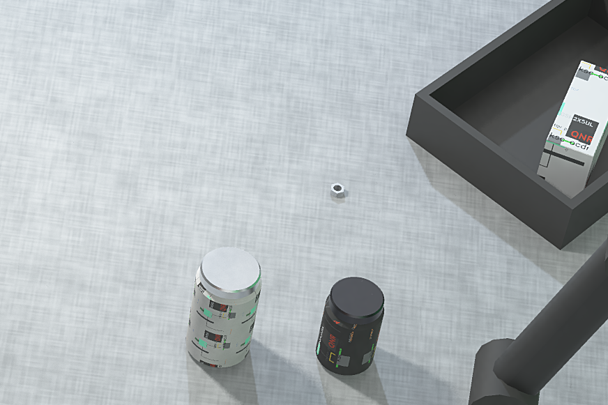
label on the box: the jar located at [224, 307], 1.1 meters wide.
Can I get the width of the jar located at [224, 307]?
It looks closer to 0.07 meters, so I'd double-check that 1.1 meters.

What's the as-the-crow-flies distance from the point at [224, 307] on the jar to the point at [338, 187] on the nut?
0.36 meters

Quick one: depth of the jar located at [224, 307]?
2.98 meters

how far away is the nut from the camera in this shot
3.3 meters

